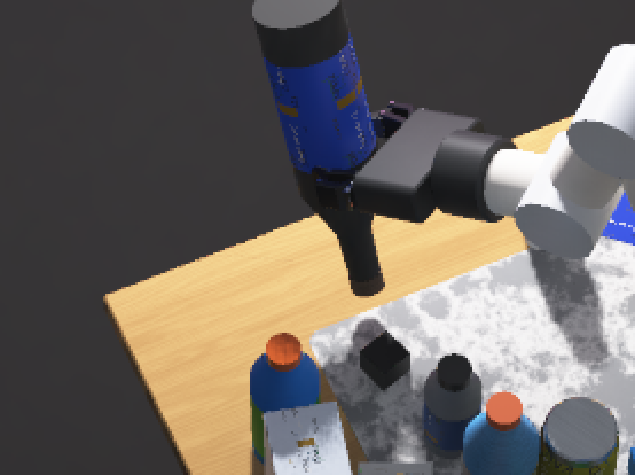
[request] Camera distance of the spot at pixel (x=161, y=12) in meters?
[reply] 4.34 metres
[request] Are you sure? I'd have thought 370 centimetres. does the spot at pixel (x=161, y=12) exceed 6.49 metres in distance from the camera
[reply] no
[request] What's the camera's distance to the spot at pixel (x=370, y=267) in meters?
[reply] 3.37 metres
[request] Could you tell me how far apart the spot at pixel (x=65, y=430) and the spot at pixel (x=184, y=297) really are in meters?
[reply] 0.67 metres
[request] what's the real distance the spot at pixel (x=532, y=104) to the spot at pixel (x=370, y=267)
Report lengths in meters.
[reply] 0.94 metres
